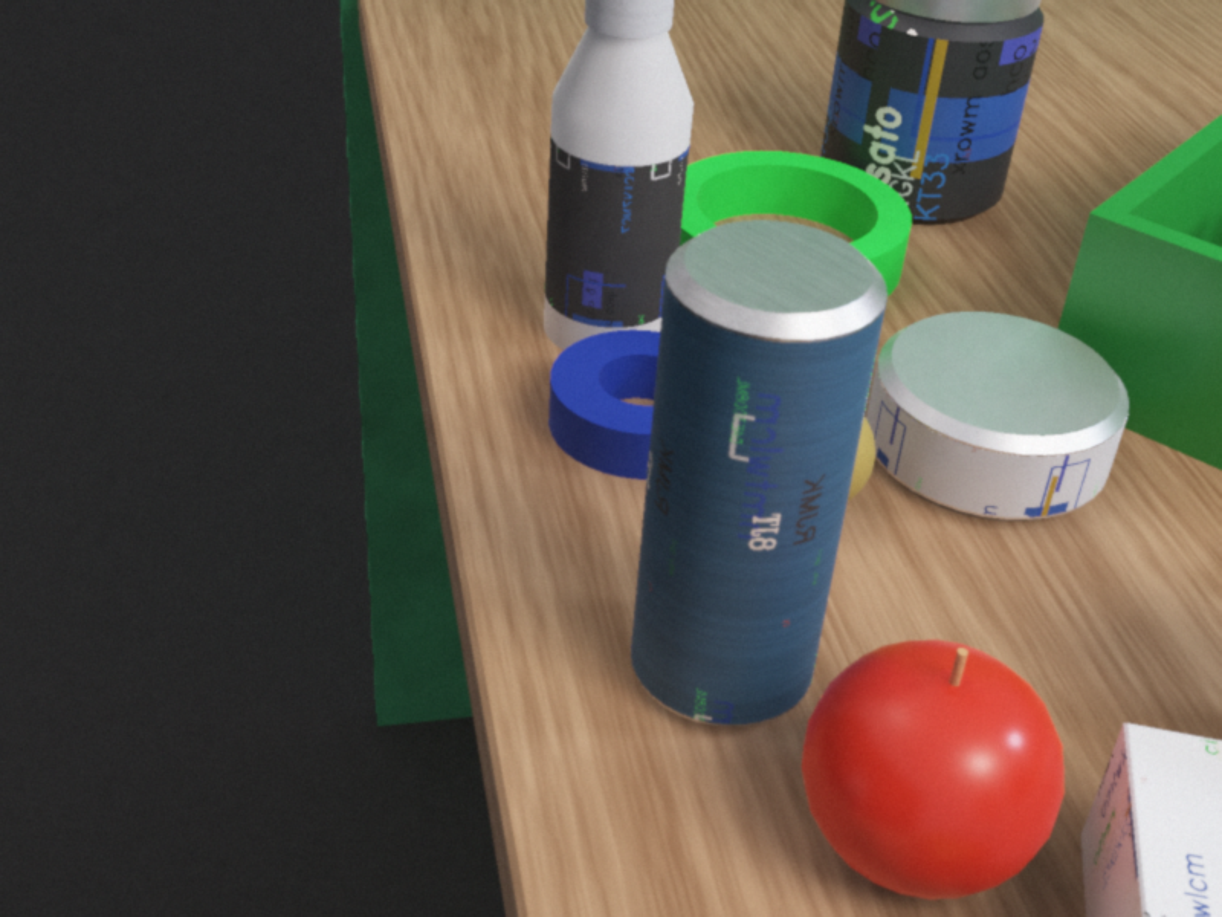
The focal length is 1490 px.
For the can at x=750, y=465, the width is 5.1 cm.
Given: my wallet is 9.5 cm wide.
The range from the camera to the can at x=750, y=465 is 35.6 cm.
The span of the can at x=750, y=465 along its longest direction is 13.7 cm.
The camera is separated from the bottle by 51.5 cm.
